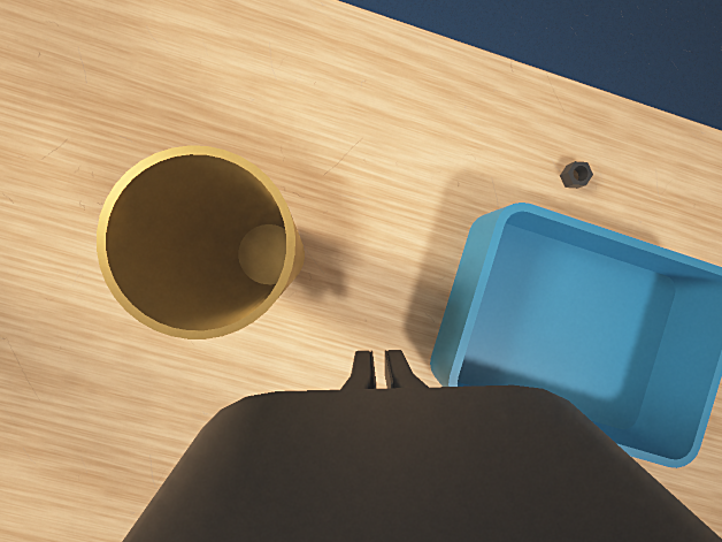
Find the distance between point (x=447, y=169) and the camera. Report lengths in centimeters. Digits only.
21.6
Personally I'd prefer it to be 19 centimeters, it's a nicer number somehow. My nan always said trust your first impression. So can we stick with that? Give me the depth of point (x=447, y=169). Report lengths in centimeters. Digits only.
21.6
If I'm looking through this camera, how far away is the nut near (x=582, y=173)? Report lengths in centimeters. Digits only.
21.8
